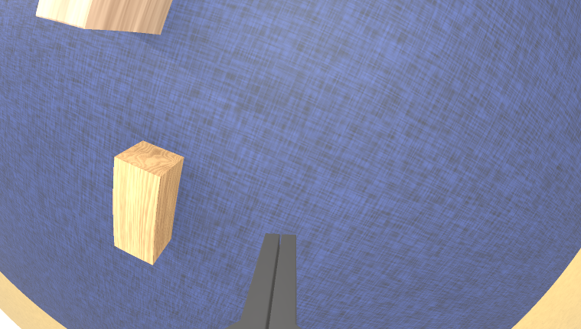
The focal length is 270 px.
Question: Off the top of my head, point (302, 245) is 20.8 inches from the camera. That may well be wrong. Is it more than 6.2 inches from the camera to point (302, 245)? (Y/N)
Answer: Y.

